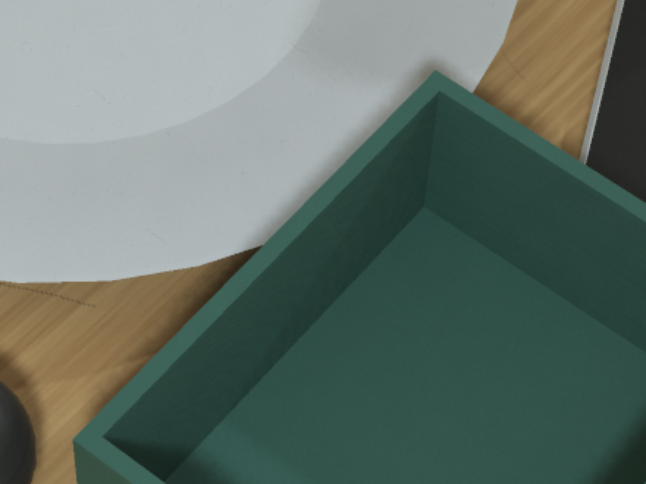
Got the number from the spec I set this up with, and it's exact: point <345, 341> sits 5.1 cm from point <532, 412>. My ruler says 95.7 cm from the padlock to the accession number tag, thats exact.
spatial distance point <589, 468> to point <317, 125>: 11.9 cm
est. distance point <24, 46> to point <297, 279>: 12.4 cm
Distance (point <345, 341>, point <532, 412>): 5.1 cm
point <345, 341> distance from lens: 59.7 cm
